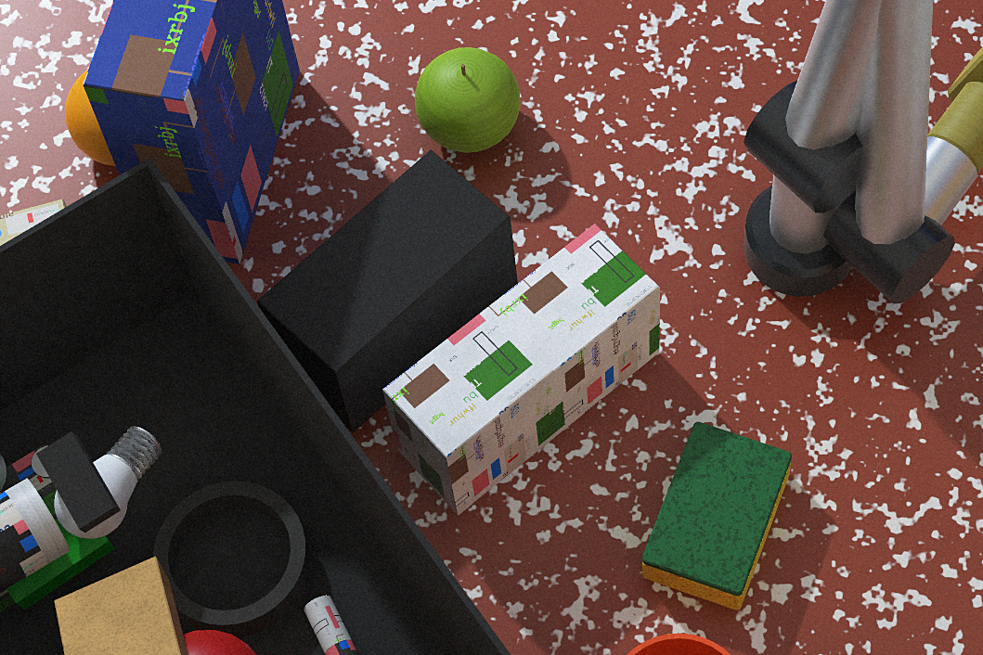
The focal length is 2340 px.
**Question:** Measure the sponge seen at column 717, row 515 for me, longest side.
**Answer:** 0.3 feet

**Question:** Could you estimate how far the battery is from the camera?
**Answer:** 4.7 feet

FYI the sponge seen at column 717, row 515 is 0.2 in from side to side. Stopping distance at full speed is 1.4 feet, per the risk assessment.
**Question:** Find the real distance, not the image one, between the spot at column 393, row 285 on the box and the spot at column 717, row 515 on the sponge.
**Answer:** 0.8 feet

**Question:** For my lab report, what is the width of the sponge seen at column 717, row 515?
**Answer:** About 0.2 feet, going by the photo. Is 0.2 in a typo?

